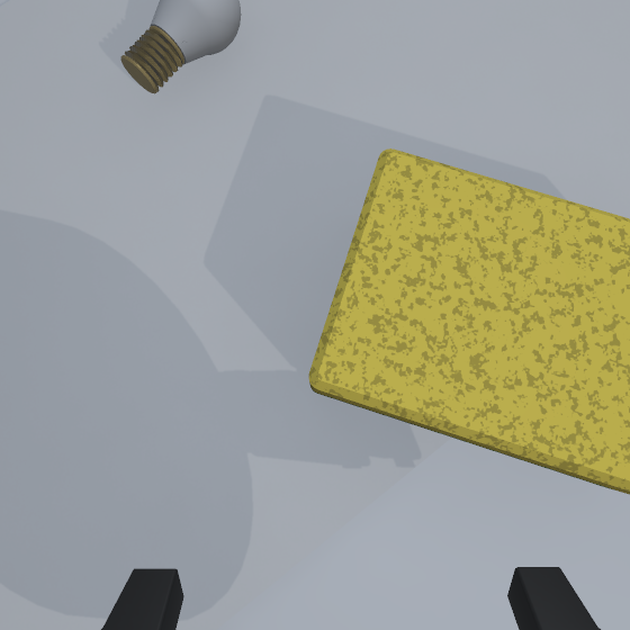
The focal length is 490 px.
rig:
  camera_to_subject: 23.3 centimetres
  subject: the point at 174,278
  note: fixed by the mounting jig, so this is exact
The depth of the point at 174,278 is 23.3 centimetres.
